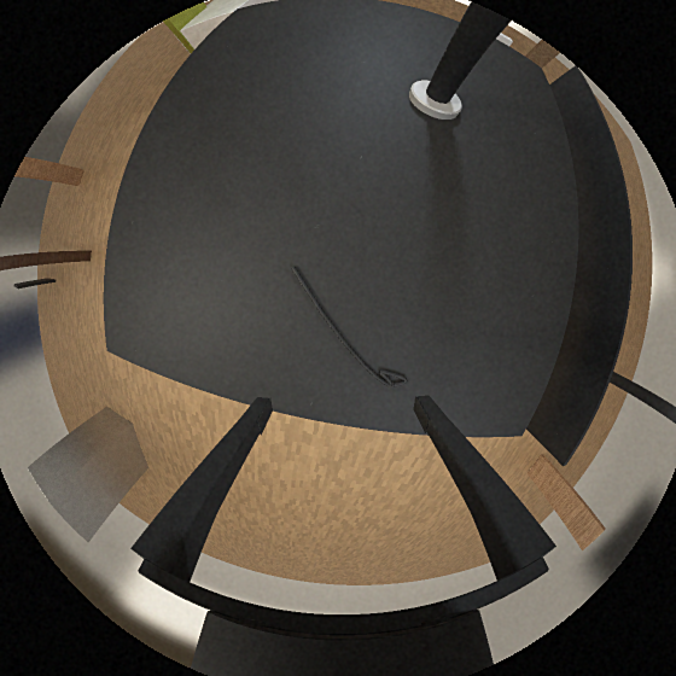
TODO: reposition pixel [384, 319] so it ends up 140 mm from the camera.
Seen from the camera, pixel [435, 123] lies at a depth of 217 mm.
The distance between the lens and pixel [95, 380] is 1247 mm.
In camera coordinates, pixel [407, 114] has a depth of 215 mm.
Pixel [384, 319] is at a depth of 300 mm.
